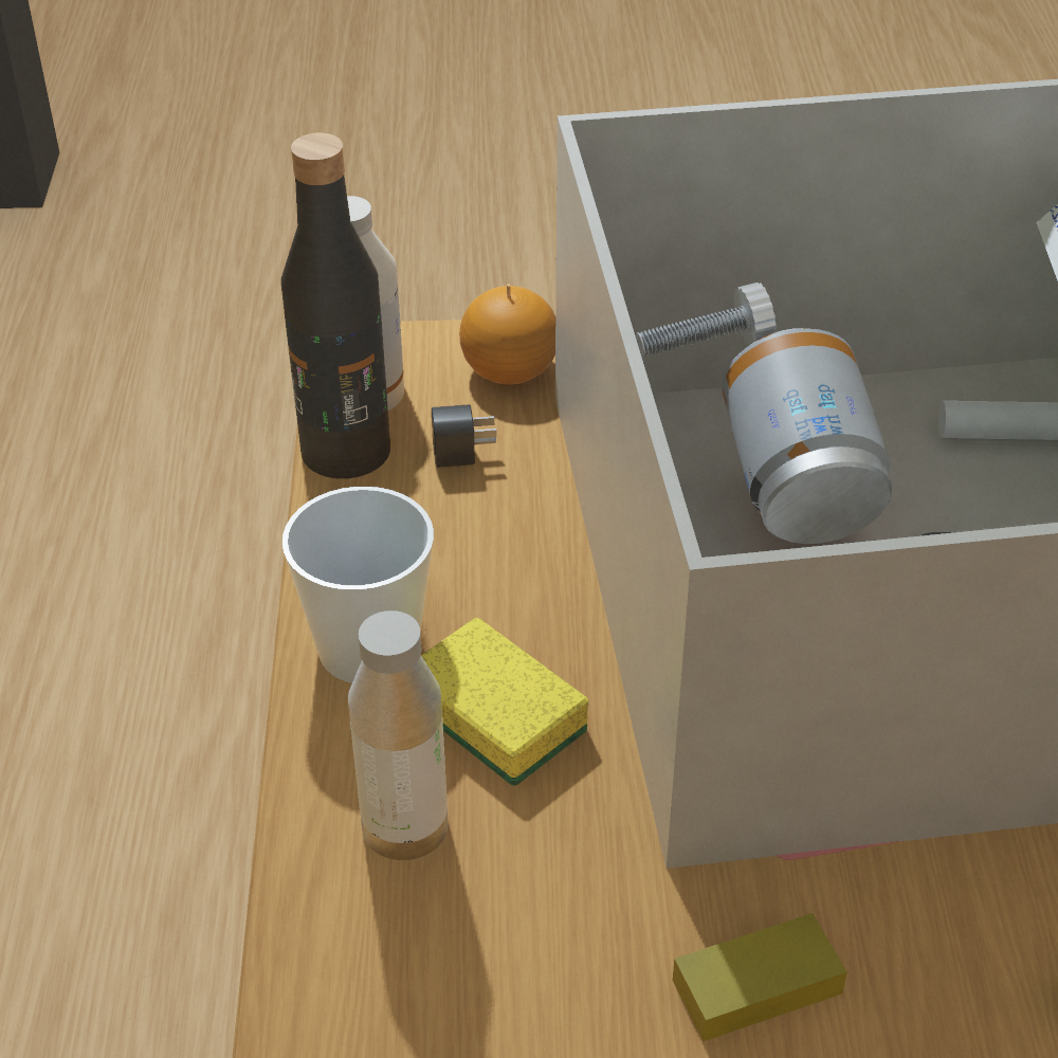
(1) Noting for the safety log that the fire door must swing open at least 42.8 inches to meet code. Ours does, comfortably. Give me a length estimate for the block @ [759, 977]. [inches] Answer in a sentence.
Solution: My estimate is 3.1 inches.
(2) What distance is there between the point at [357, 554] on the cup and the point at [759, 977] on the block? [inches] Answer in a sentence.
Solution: The distance is about 13.7 inches.
